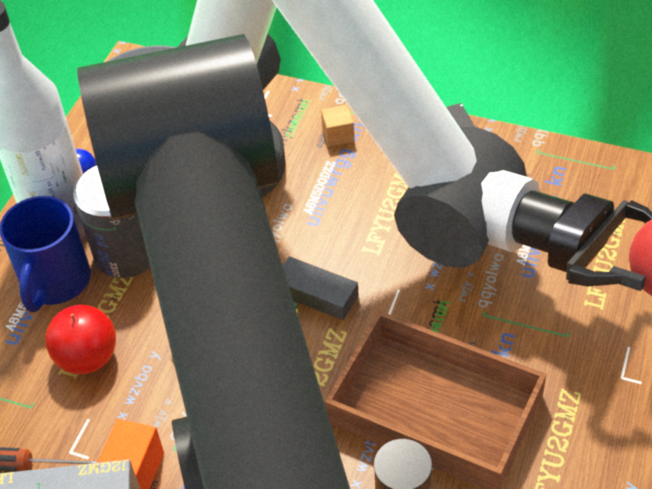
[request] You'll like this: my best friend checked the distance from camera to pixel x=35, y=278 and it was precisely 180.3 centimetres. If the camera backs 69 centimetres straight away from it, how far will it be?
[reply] 249.3 centimetres
